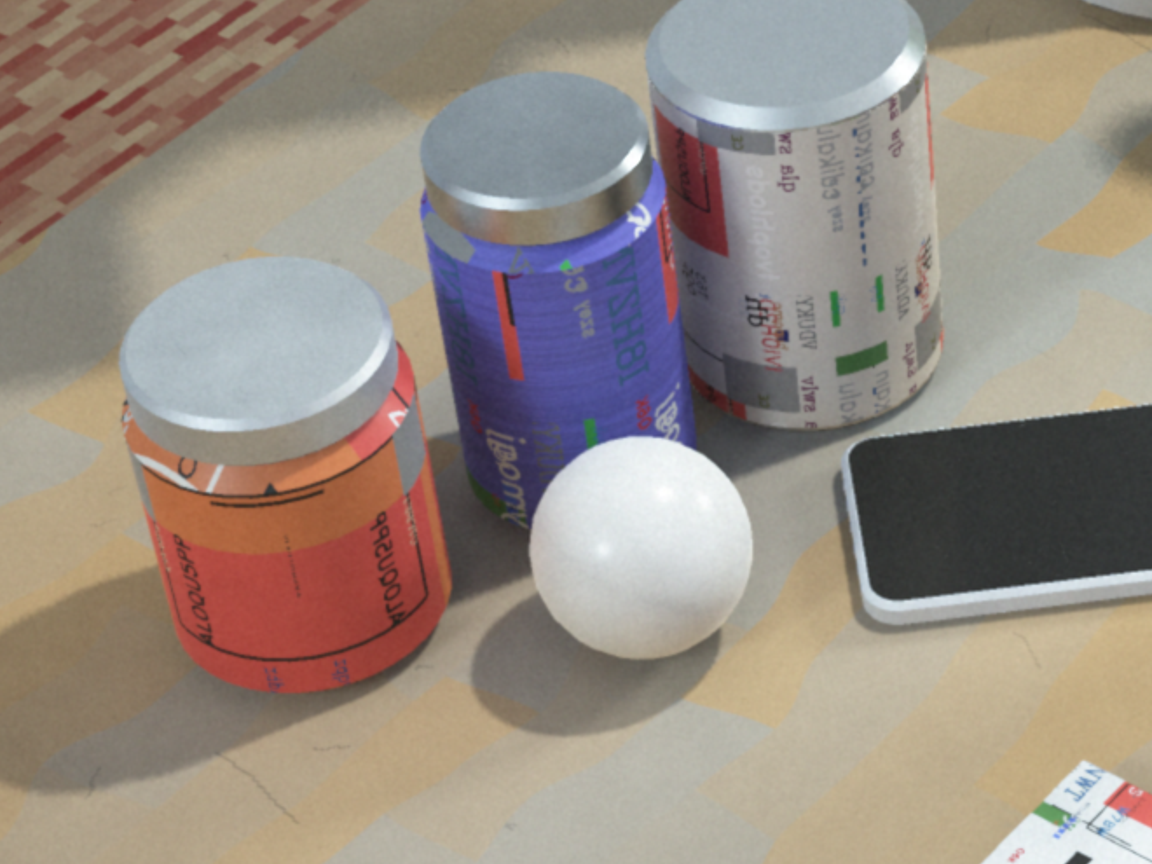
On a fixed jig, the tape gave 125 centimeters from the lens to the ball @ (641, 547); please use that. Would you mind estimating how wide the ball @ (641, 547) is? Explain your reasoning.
Depth = 125.0 cm (as stated)
Endpoints: (563, 626), (718, 470)
Apparent size = √((718 - 563)² + (626 - 470)²) = 220 px
Focal length ≈ 3620 px
True size = depth · apparent size / focal length = 125.0 · 220 / 3620 = 7.6 cm
